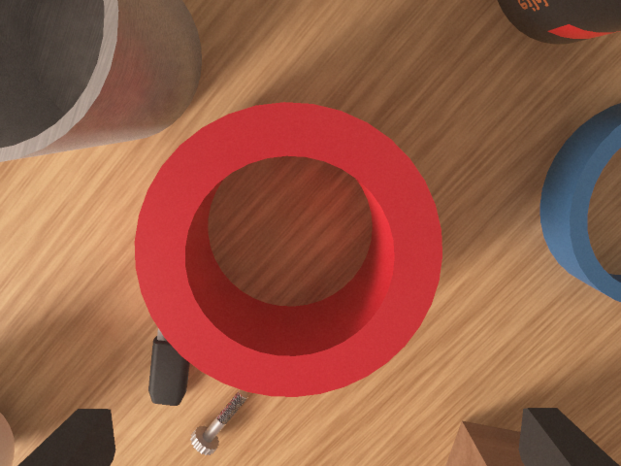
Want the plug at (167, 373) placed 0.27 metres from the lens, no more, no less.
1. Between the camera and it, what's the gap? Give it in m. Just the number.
0.221
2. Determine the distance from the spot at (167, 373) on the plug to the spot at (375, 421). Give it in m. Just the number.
0.109
